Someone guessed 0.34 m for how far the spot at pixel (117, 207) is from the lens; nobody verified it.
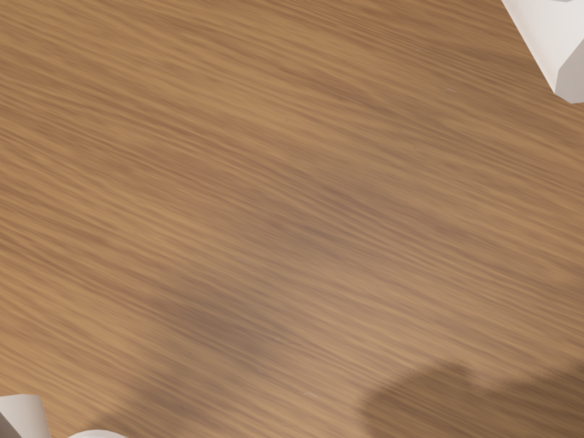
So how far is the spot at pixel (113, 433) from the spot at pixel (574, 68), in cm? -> about 38 centimetres
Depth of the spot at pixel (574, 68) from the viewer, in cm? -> about 16.3 centimetres
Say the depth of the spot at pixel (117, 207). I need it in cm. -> about 54.7 centimetres
